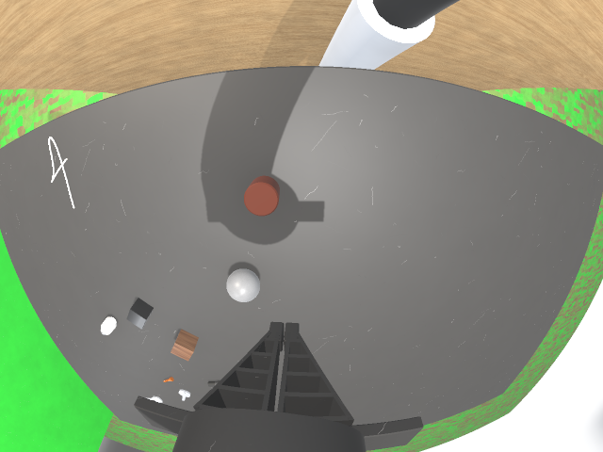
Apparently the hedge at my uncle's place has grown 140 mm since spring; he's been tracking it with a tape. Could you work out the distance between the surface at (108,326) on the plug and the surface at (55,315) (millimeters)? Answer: 220 mm
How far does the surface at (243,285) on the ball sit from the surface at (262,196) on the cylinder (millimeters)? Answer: 103 mm
